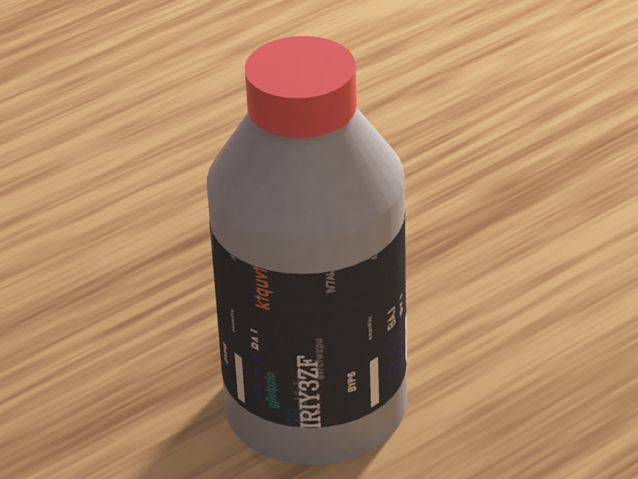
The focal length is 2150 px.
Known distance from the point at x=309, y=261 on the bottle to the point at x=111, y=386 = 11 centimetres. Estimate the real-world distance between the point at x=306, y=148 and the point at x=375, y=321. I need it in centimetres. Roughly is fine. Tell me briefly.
I get 6 centimetres.

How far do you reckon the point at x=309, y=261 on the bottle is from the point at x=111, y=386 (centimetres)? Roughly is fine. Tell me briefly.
11 centimetres, as you mentioned.

